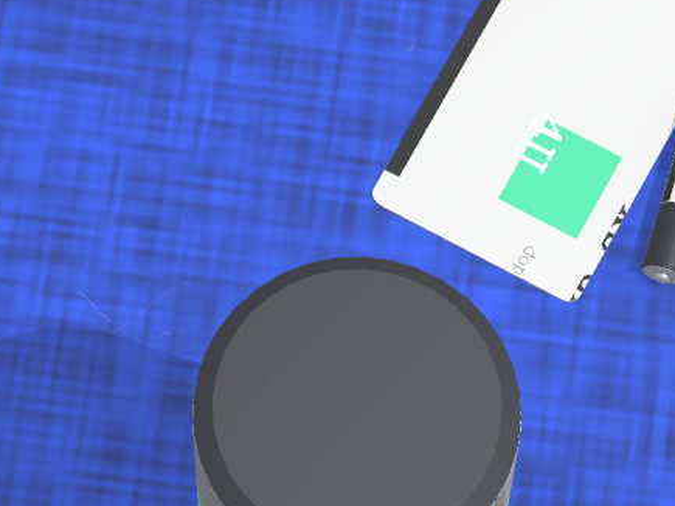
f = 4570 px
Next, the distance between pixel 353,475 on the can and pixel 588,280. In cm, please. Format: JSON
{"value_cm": 15.6}

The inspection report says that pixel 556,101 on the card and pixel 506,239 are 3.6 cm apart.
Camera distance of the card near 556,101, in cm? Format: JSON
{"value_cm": 106.3}

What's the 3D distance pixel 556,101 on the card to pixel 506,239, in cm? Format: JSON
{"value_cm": 3.6}

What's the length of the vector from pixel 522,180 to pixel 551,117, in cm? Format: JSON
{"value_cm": 1.7}

